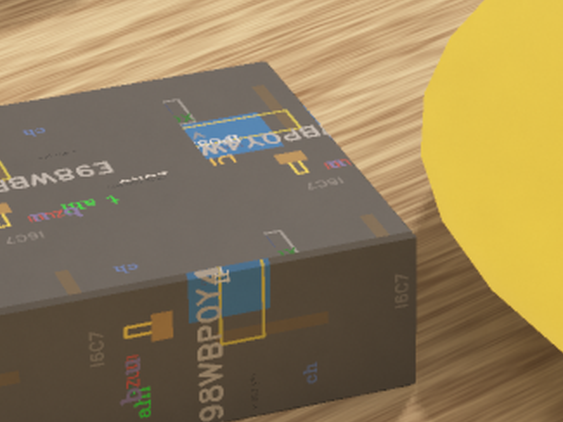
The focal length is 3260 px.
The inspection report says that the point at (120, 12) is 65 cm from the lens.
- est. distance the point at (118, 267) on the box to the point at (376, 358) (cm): 4.6
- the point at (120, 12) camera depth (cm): 65
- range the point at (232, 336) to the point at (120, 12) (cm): 15.9
